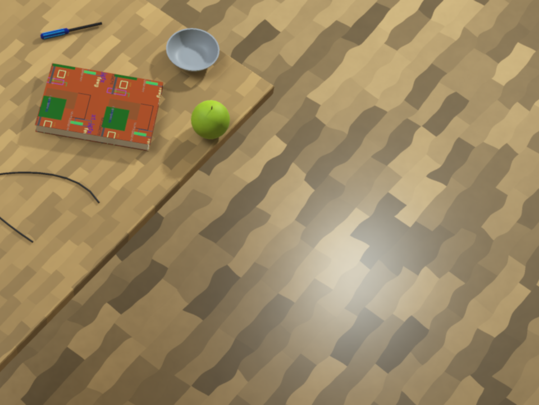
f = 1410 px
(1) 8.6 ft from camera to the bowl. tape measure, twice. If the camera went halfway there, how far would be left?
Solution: 4.3 ft
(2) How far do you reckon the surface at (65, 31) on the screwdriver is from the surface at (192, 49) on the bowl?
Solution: About 0.8 ft
